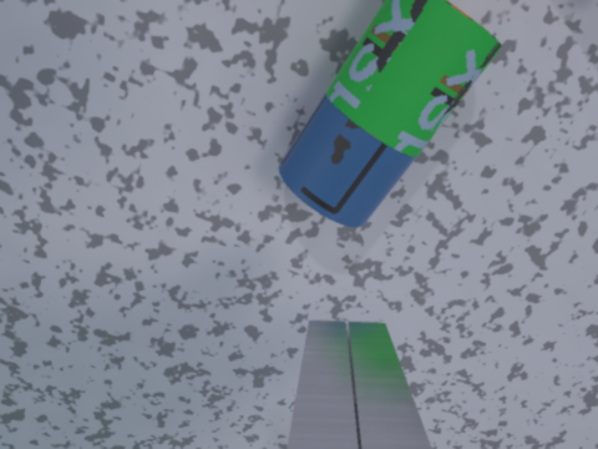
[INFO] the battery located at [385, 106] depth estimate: 10.3 cm
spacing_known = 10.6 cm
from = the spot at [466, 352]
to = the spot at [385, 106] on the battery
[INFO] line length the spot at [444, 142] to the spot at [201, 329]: 9.4 cm
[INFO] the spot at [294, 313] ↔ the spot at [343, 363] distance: 7.5 cm
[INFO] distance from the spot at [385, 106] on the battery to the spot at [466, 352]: 10.6 cm
